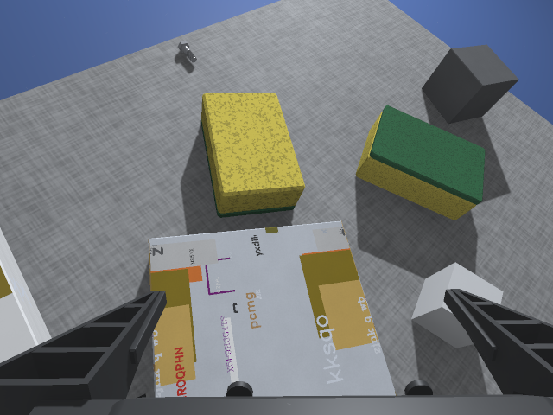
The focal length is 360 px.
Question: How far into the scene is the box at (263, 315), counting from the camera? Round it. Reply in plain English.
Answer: The box at (263, 315) sits 8in from the camera.

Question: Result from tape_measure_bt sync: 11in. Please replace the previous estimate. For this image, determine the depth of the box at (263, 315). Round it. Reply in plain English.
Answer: The box at (263, 315) is at a depth of 11in.

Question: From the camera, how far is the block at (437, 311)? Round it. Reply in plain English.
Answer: The camera depth at the block at (437, 311) is 12in.

